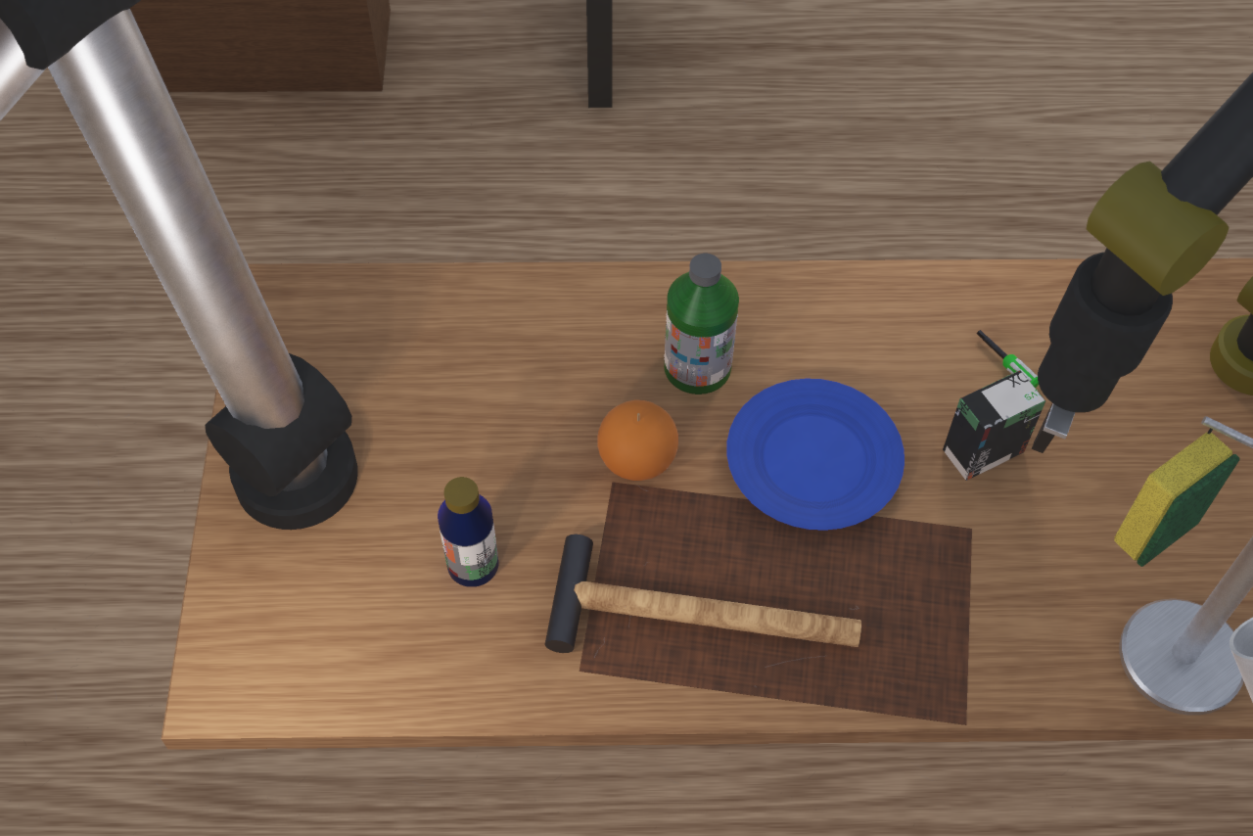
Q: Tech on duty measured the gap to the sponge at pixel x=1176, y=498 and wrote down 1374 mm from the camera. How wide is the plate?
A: 212 mm
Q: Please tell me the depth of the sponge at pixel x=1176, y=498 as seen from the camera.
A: 1374 mm
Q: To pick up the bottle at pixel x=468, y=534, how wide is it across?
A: 57 mm
